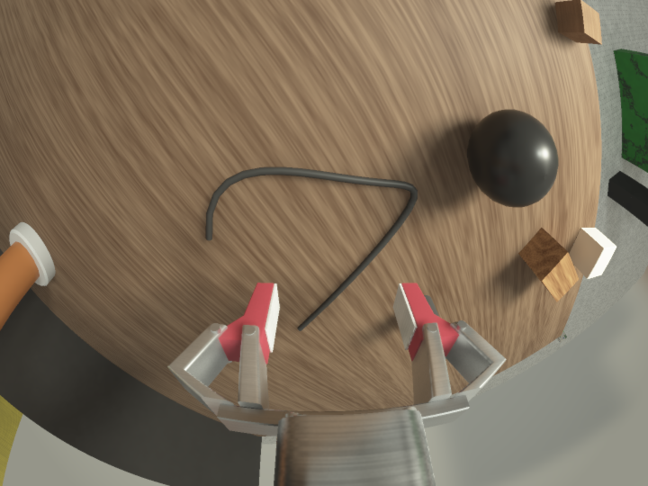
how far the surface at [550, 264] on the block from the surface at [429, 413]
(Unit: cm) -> About 19.3 cm apart.
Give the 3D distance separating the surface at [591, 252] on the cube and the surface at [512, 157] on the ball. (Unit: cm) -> Just about 21.9 cm.
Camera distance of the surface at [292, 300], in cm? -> Close to 21.5 cm.
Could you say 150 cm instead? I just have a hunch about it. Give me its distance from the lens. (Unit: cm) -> 21.5 cm.
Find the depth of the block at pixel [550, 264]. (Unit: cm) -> The depth is 16 cm.
